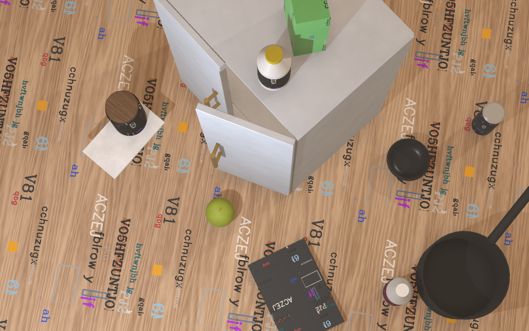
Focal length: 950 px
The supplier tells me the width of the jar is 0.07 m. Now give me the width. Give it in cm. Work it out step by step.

Physical size ≈ 7.0 cm, as given
No estimate is needed, so the answer is 7.0 cm.
